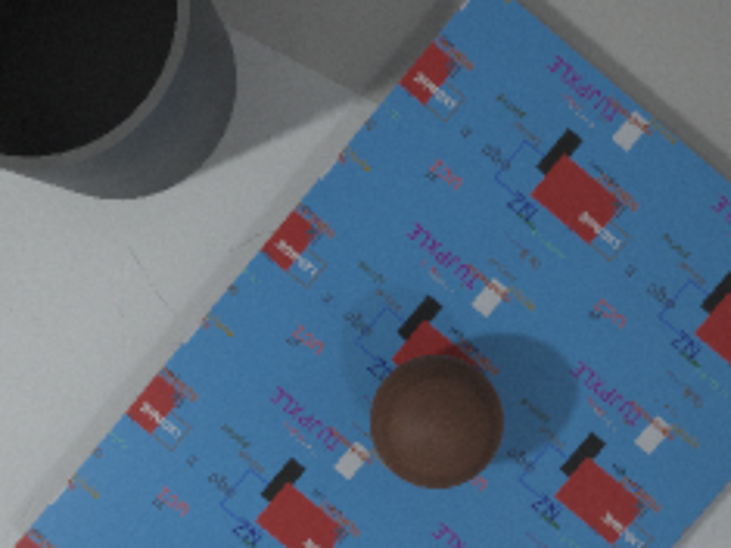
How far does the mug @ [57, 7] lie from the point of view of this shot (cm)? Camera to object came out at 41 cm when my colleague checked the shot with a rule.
41 cm
